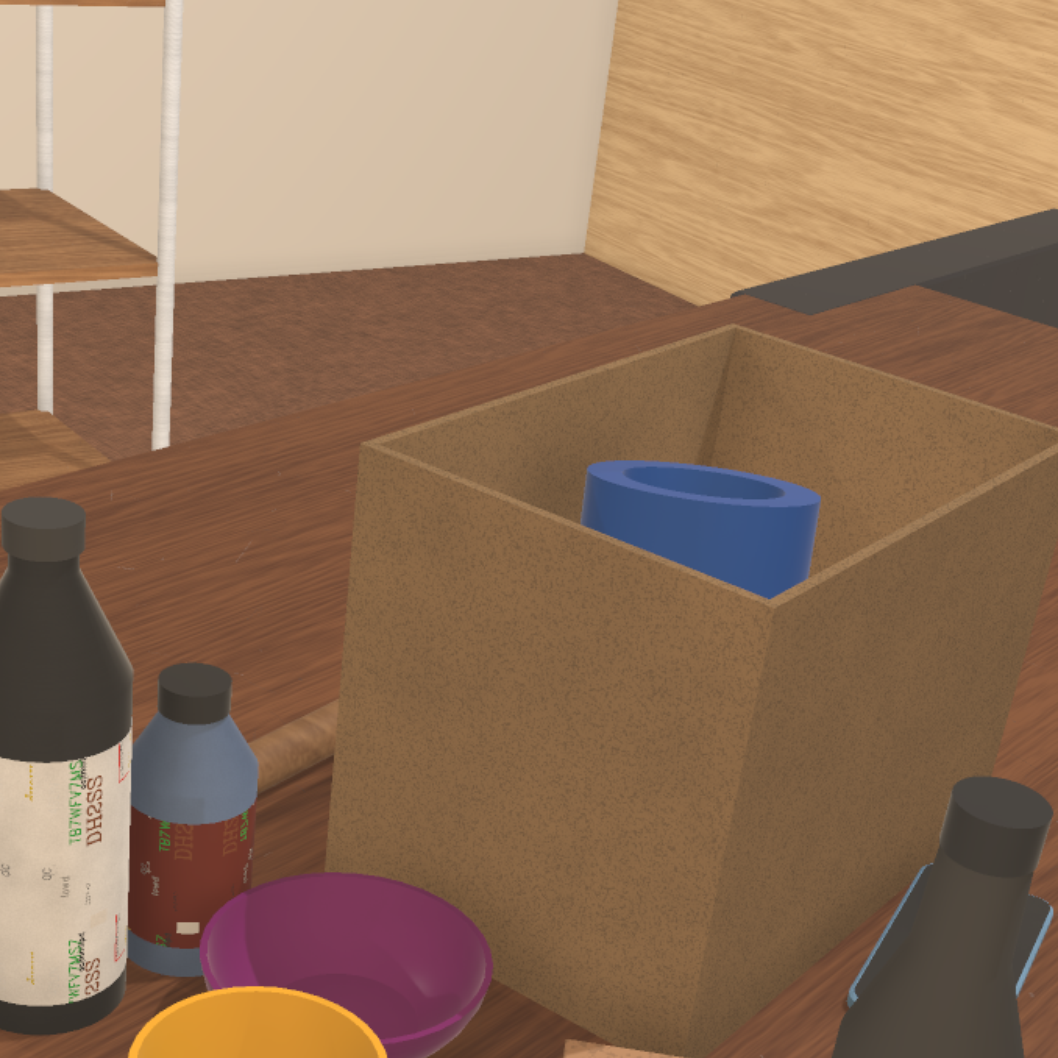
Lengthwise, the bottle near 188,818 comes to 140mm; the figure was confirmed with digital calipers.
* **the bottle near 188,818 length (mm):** 140
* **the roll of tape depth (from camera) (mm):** 855
